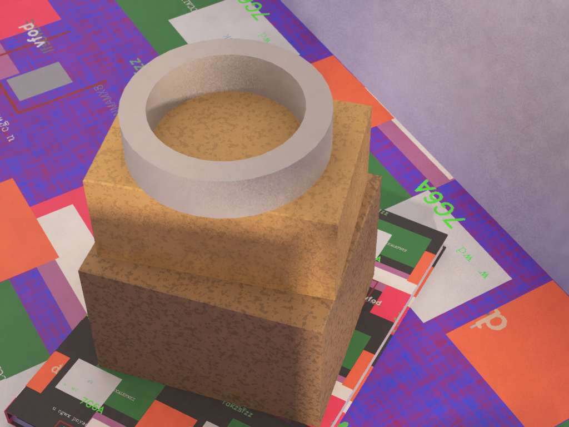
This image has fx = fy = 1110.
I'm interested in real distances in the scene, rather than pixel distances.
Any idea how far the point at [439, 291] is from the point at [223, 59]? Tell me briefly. Straight line: 21.4 cm.
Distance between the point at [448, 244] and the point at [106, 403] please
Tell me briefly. The distance is about 23.7 cm.
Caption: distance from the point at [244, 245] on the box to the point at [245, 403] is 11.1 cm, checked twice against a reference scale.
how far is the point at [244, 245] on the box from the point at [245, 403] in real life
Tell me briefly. I get 11.1 cm.
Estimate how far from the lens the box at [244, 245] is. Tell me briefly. It's 53.1 cm away.
